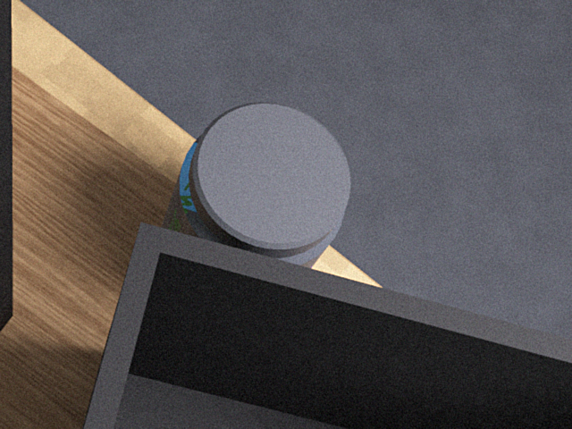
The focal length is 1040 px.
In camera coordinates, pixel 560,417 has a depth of 17.2 inches.
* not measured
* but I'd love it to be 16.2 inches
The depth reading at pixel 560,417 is 17.2 inches.
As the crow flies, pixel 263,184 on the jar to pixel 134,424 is 5.6 inches.
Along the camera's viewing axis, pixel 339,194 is 17.9 inches out.
